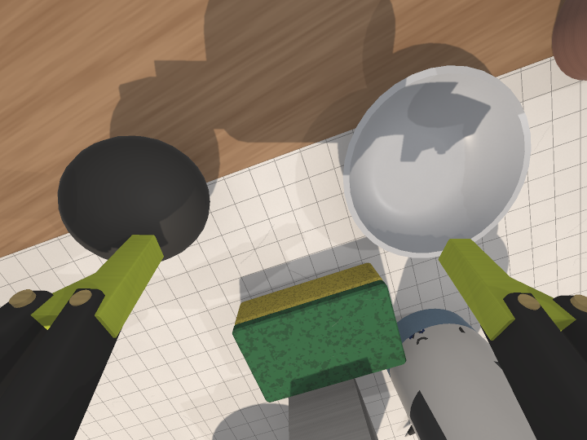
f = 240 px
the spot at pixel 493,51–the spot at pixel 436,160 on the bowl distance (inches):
2
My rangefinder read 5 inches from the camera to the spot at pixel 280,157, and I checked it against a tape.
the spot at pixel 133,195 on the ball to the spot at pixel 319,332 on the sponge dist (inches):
4
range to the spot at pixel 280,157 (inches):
5
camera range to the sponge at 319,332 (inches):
5
